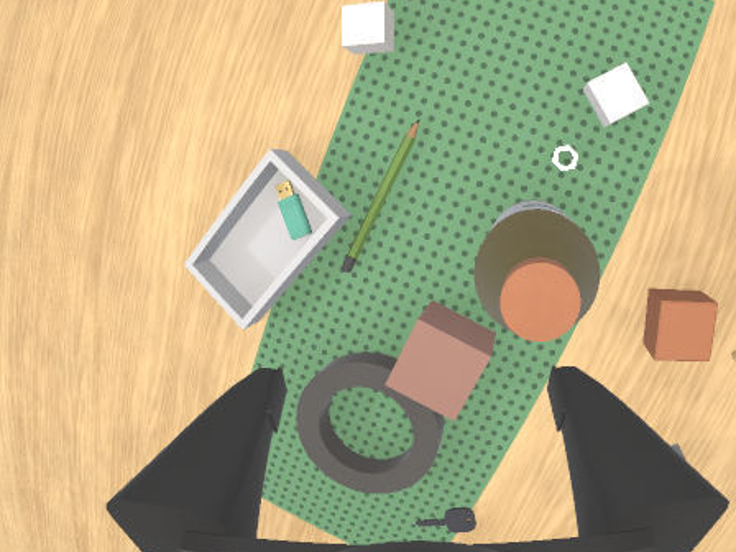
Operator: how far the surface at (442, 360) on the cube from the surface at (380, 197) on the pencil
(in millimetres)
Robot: About 123 mm
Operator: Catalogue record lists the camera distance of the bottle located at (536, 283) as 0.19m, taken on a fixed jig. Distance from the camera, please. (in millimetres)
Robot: 190 mm
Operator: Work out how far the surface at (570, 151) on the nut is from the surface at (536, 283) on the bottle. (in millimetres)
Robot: About 188 mm
